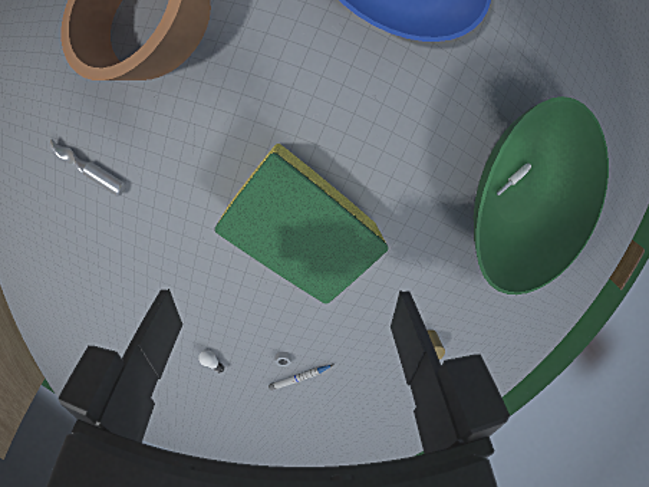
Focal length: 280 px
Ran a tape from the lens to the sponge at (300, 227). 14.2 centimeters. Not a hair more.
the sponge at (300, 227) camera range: 14.2 centimeters.
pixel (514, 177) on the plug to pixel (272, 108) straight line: 17 centimeters.
